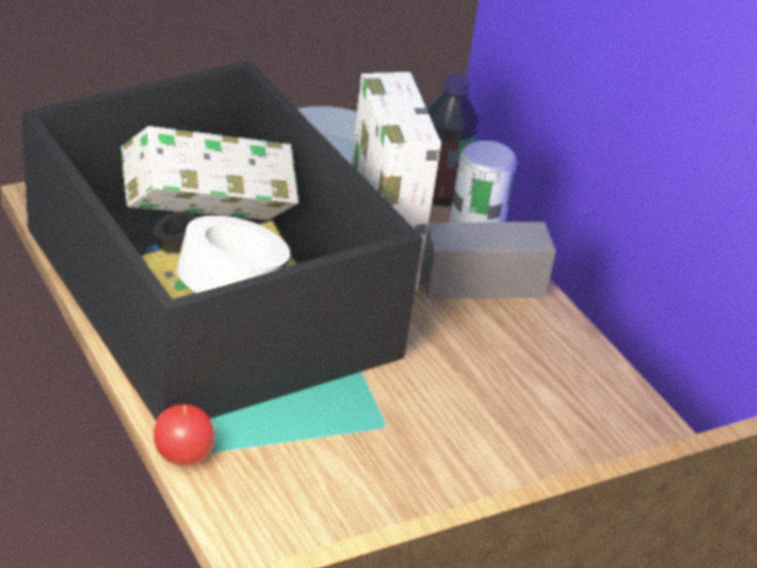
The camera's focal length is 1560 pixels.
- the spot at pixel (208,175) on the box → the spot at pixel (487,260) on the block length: 0.35 m
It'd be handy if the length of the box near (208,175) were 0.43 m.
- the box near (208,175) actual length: 0.2 m
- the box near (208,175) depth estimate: 1.73 m
